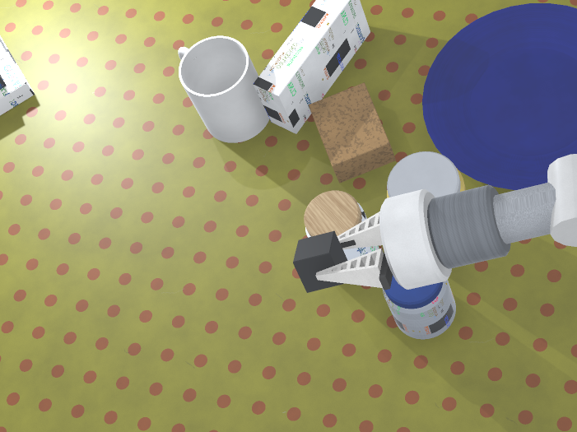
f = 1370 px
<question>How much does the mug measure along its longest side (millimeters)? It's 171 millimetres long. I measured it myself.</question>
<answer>171 millimetres end to end.</answer>
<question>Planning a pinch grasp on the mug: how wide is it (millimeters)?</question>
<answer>106 millimetres wide.</answer>
